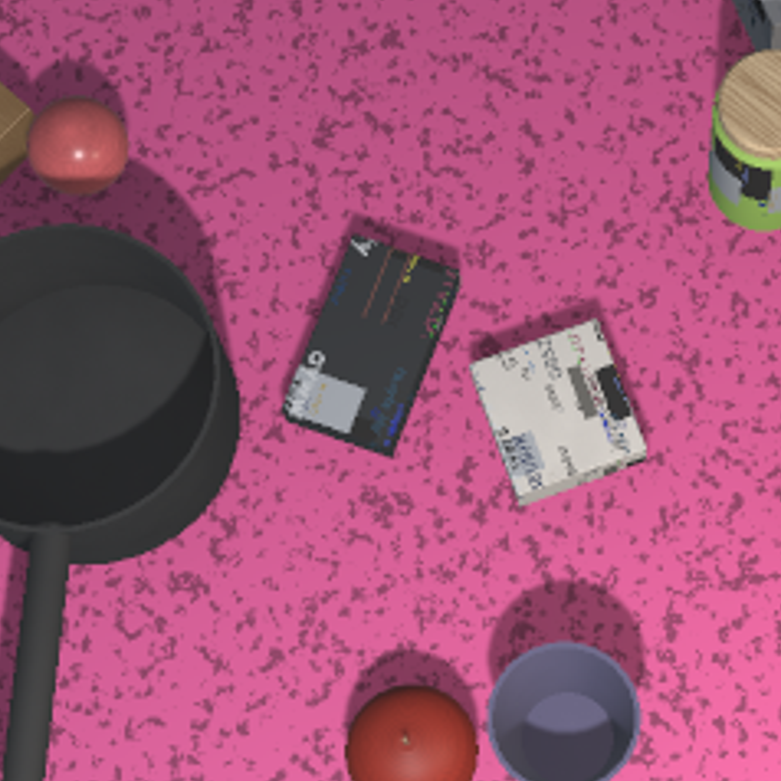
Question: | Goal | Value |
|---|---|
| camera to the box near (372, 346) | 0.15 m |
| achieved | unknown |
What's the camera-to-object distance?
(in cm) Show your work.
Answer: Physical span: about 11.2 cm
Endpoints: (335, 437), (408, 254)
Span in the image = sqrt((408 - 335)^2 + (437 - 254)^2) = 197 px
Focal length: about 2660 px
Depth = focal length * physical span / span in the image = 2660 * 11.2 / 197 = 151.2 cm
